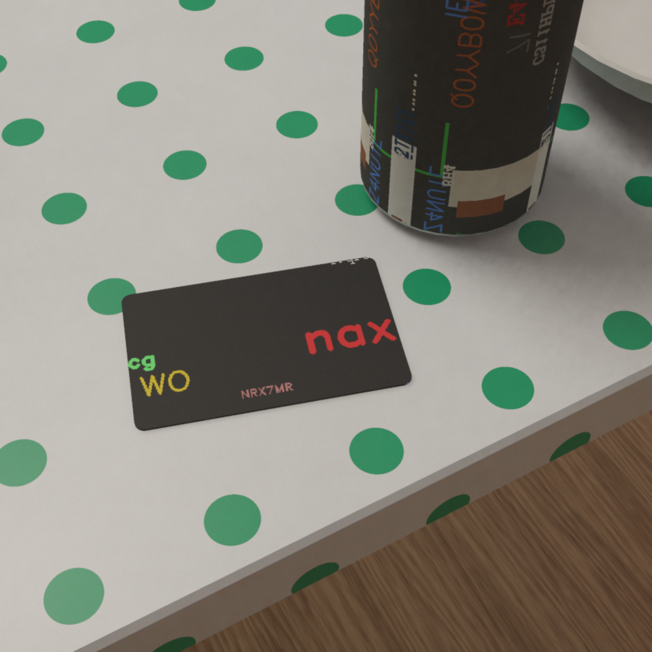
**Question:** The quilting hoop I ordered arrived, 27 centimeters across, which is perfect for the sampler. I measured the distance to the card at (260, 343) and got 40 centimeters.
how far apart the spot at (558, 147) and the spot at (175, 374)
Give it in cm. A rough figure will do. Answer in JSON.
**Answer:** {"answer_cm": 21}

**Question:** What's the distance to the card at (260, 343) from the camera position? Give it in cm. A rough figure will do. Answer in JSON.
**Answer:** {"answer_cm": 40}

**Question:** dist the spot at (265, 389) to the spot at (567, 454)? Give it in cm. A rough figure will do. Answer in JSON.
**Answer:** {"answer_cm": 134}

